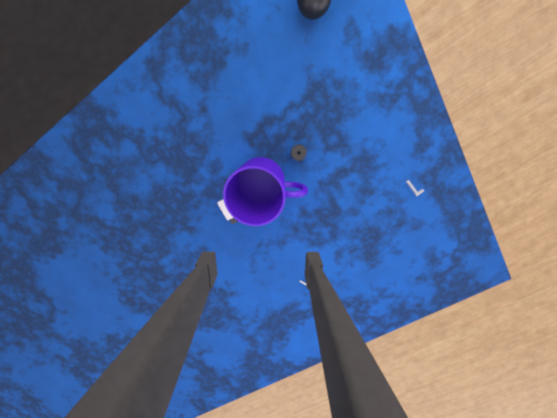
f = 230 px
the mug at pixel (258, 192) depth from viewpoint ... 0.416 m
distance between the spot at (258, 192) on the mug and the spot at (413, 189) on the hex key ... 0.282 m
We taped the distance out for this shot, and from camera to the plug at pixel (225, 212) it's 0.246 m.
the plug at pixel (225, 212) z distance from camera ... 0.246 m
